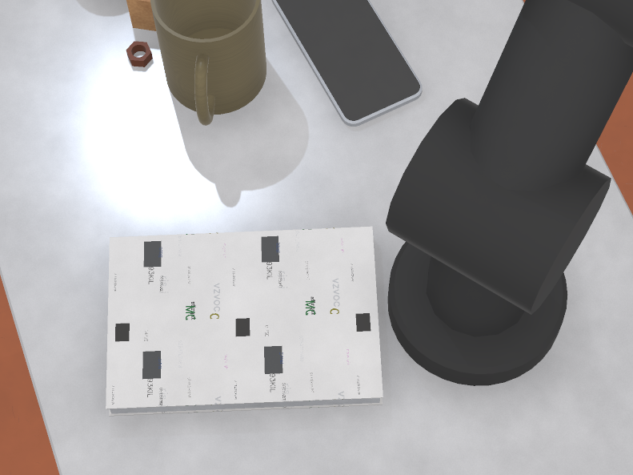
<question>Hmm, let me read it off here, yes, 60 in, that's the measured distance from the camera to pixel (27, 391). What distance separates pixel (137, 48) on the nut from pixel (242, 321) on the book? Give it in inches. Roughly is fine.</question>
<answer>Pixel (137, 48) on the nut and pixel (242, 321) on the book are 9 in apart.</answer>
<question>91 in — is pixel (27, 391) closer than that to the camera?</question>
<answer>yes</answer>
